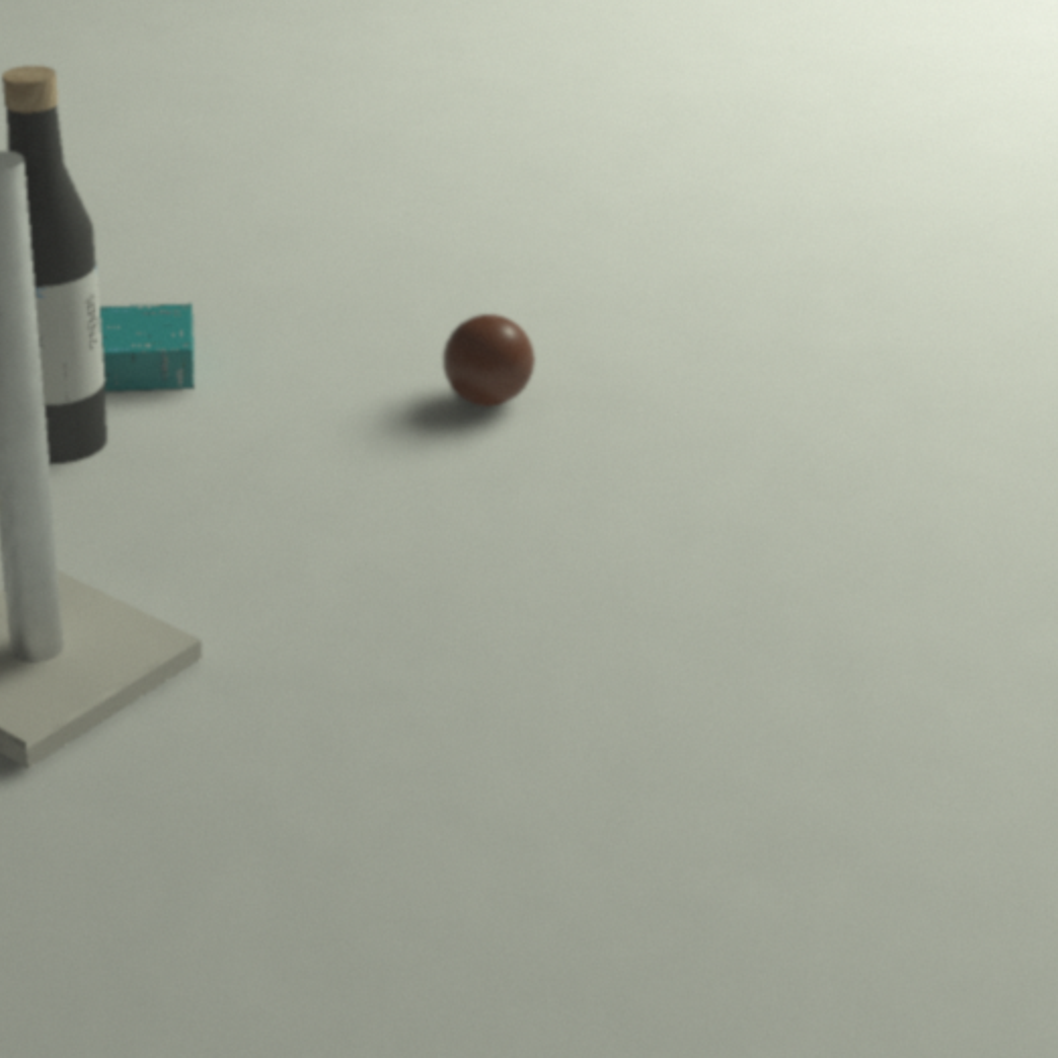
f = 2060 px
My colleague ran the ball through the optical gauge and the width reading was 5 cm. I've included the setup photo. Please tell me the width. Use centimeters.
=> 5
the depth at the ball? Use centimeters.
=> 112.6
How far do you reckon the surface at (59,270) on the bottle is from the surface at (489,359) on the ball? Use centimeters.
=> 24.2
